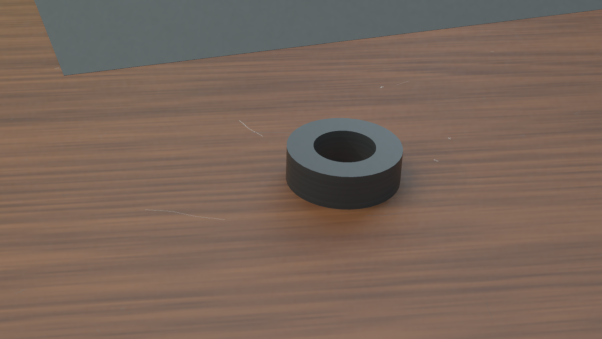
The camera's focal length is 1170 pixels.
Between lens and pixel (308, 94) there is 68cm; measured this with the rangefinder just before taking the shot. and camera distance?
68cm
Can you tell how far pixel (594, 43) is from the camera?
75.3cm
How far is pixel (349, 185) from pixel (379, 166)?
1.9cm
